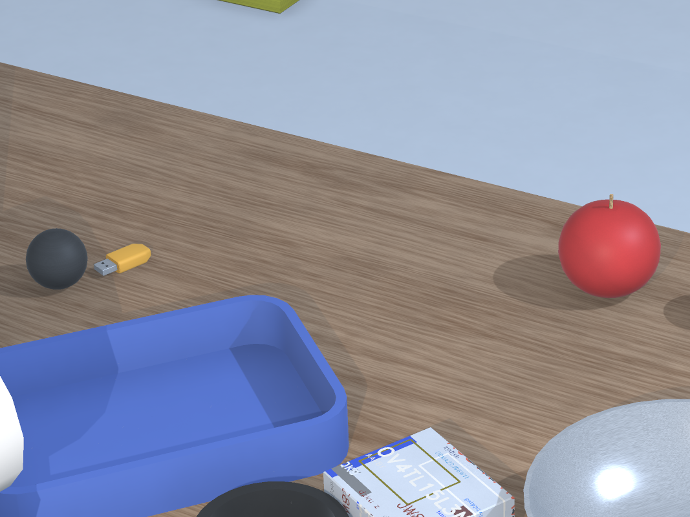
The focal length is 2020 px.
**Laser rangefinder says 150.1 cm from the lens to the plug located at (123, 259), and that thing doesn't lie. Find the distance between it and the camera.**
150.1 cm

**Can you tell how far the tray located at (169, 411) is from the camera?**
134.4 cm

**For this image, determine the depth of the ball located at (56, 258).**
145.9 cm

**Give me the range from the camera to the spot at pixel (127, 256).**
150.5 cm

